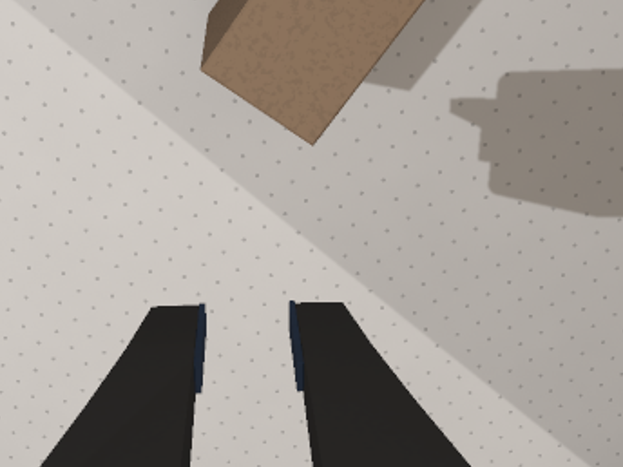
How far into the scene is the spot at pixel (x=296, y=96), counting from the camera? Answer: roughly 18 centimetres
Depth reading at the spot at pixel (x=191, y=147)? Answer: roughly 28.1 centimetres
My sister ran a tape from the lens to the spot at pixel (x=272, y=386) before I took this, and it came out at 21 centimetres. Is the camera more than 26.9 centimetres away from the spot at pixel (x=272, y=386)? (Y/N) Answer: N
